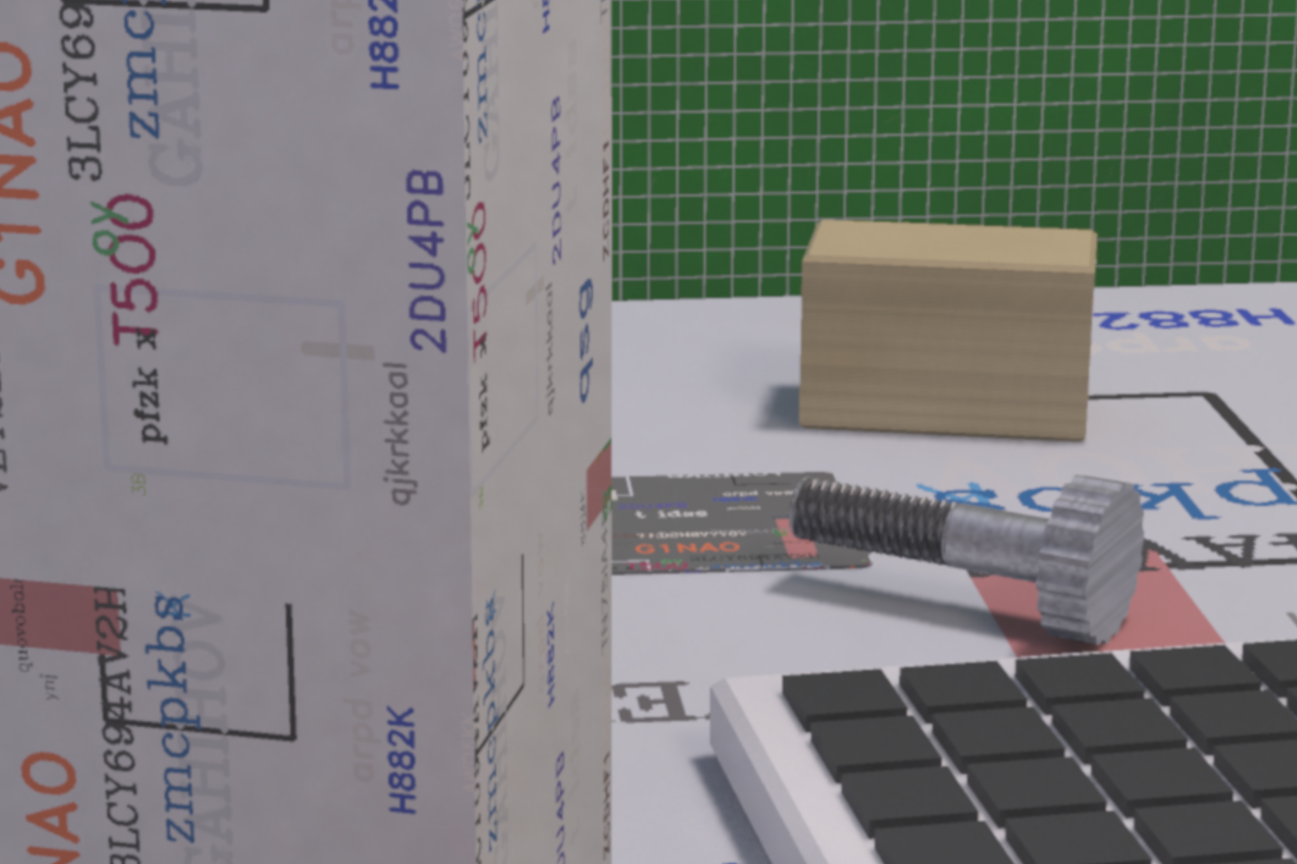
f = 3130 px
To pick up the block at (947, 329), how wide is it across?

The physical width of the block at (947, 329) comes out to 6 cm.

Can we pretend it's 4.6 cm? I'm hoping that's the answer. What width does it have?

The physical width of the block at (947, 329) comes out to 6 cm.

